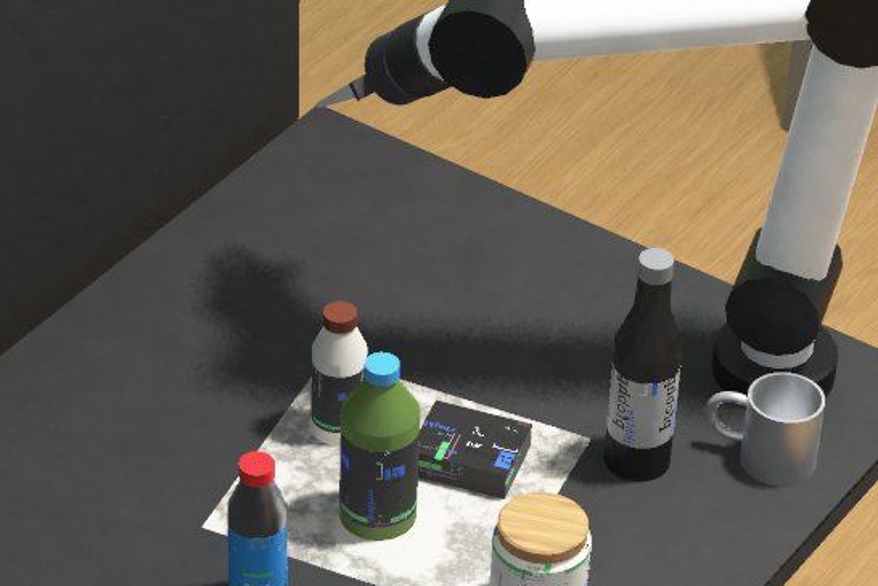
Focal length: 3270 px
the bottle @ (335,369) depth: 2.9 meters
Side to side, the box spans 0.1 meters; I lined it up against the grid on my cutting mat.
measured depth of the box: 3.1 meters
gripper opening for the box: 0.1 meters
